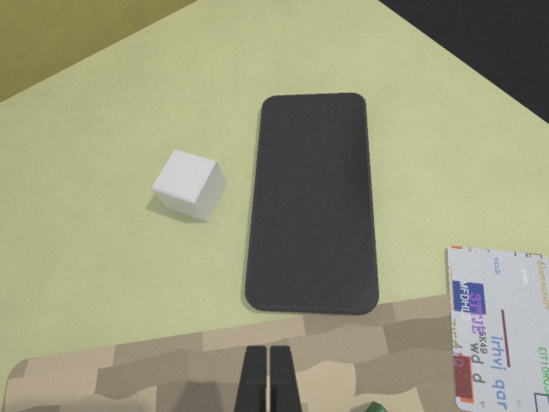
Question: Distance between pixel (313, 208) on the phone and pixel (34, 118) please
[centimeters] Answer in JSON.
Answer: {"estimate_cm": 25.4}

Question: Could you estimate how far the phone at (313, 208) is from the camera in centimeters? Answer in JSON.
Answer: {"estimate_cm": 22.3}

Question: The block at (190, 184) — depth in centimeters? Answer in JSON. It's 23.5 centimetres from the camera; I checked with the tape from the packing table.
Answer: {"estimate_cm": 23.5}

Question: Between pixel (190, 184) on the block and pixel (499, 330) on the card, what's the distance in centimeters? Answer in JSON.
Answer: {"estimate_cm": 20.7}

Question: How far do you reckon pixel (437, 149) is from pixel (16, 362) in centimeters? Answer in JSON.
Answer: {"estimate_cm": 32.6}

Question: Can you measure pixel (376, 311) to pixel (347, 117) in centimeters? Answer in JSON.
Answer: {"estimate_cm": 14.4}

